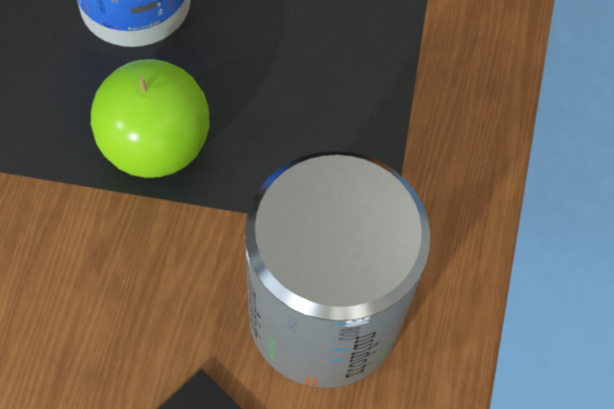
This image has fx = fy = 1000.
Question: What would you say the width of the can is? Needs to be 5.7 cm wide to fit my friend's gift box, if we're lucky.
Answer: The width of the can is 7 cm.

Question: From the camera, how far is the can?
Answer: Relative to the camera, the can sits at a depth of 38.9 cm.

